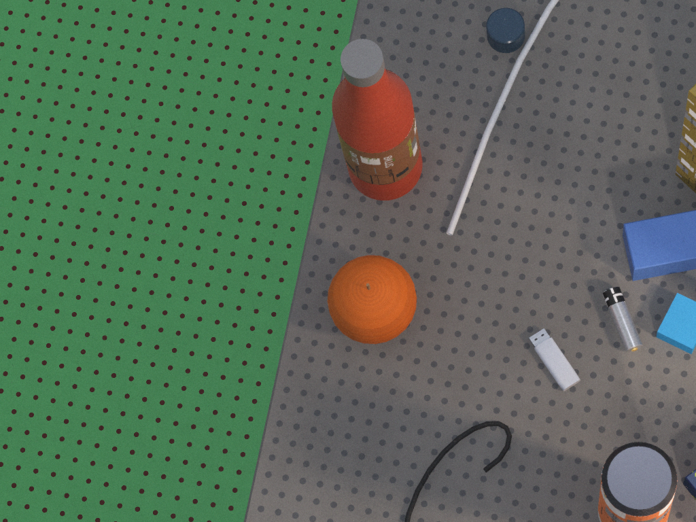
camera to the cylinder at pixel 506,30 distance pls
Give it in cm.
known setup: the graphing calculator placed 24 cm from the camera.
180 cm

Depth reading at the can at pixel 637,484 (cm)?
158 cm

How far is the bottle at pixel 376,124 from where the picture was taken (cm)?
165 cm

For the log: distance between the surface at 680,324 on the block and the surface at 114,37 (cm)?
105 cm

